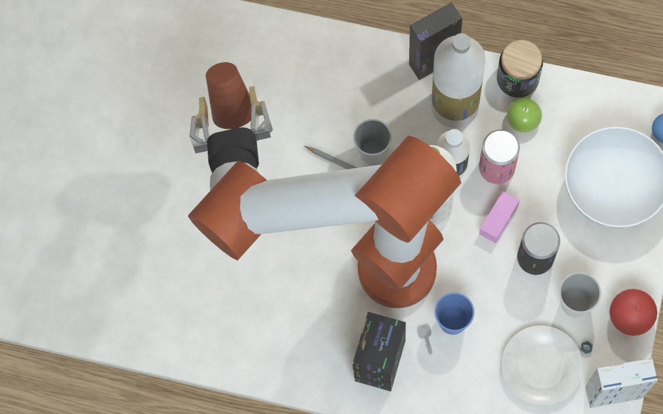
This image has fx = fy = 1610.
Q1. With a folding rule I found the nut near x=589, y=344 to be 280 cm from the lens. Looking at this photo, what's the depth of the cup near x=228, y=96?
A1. About 267 cm.

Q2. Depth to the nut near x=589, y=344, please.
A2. 280 cm.

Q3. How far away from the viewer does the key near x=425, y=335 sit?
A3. About 282 cm.

